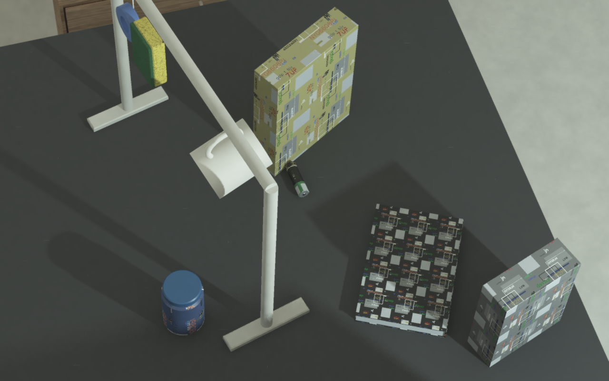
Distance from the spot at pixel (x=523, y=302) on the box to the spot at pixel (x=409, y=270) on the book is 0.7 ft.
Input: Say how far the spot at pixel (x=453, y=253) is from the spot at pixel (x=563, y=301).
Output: 0.6 ft
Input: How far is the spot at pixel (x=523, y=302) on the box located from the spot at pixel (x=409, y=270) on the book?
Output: 0.7 ft
